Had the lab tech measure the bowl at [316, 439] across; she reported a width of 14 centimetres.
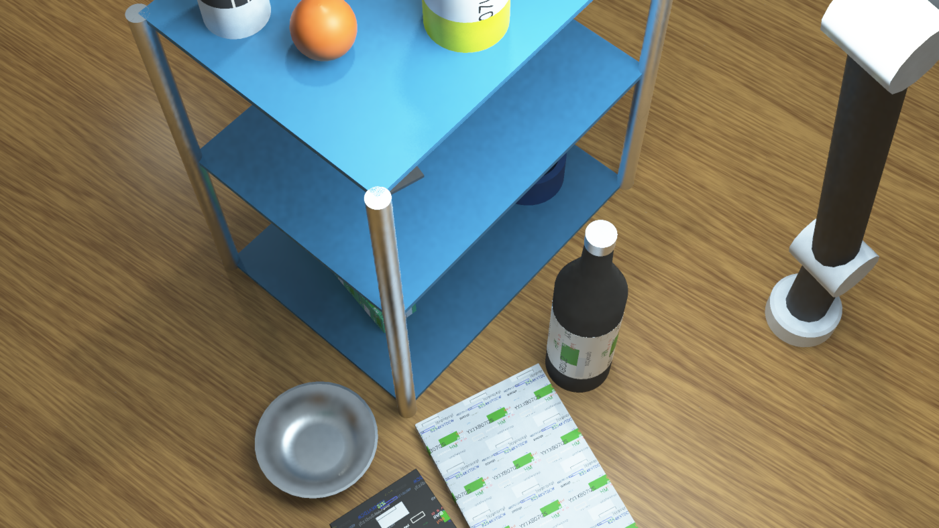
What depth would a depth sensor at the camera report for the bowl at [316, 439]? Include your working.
Physical size = 14.0 cm (from the question)
Edge pixels: (272, 483), (359, 396)
Size in pixels = sqrt((359 - 272)^2 + (483 - 396)^2) = 123 px
Focal length: about 1200 px
Distance from the camera = focal length * physical size / size in pixels = 1200 * 14.0 / 123 = 136.6 cm
